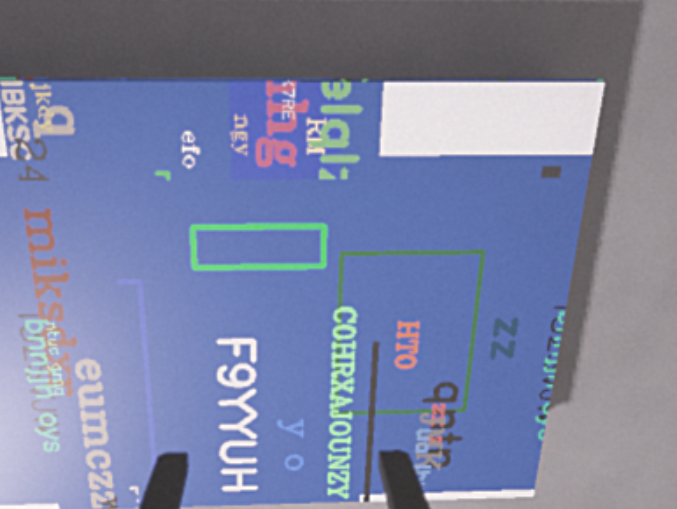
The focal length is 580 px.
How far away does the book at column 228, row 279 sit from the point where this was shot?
The z-distance from the camera to the book at column 228, row 279 is 18.5 cm.
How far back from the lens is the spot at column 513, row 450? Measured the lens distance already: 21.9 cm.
The camera is separated from the spot at column 513, row 450 by 21.9 cm.
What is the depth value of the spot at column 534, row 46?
Relative to the camera, the spot at column 534, row 46 sits at a depth of 21.1 cm.
